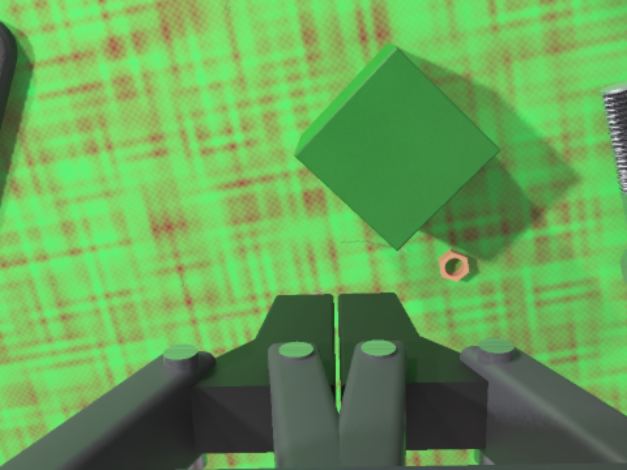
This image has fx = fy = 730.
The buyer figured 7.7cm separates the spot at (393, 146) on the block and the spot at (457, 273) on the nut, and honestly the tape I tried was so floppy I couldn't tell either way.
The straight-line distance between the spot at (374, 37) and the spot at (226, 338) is 12.2cm.
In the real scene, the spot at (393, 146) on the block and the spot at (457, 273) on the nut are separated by 7cm, point to point.
